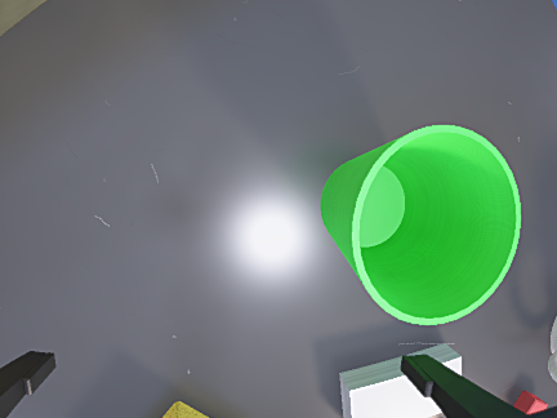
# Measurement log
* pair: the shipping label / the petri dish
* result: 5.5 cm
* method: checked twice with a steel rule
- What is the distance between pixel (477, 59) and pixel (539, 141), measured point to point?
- 8.5 cm.
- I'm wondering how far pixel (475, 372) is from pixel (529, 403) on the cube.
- 7.2 cm.
